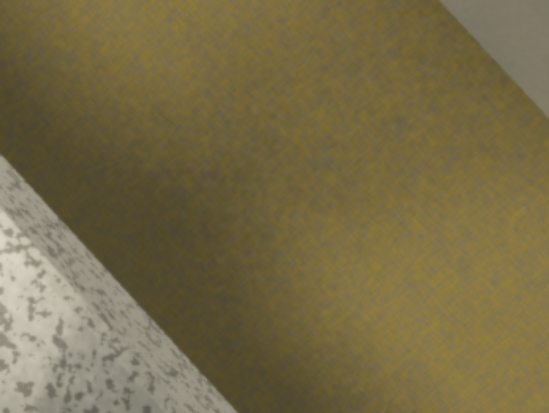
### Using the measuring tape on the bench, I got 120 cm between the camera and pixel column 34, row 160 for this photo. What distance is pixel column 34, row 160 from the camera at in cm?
It's 120 cm, as stated.

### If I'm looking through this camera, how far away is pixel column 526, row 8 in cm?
Depth: 91.9 cm.

